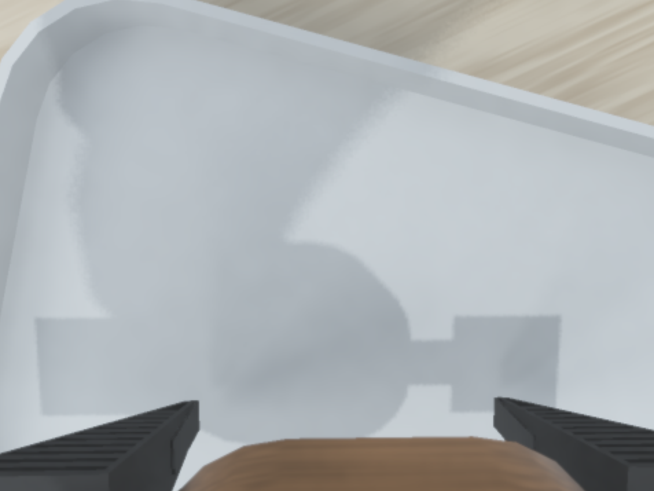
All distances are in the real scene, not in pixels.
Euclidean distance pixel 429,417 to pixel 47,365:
12.7 centimeters.
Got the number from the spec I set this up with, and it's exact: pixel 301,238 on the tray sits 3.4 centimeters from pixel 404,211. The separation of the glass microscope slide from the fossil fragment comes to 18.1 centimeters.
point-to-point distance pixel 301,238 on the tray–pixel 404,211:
3.4 centimeters.
